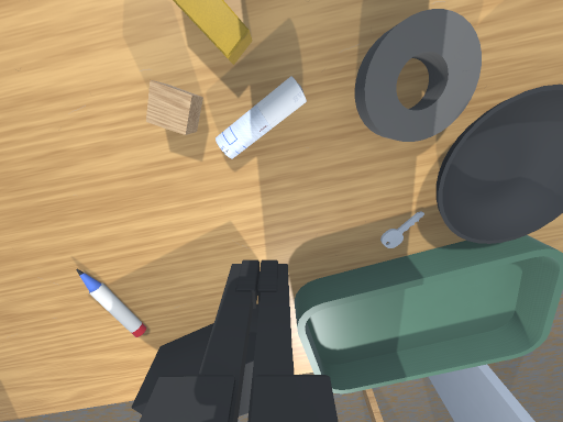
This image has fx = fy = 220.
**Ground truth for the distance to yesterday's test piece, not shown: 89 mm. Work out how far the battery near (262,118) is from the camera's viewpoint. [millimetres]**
145 mm

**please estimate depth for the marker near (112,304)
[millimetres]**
217 mm

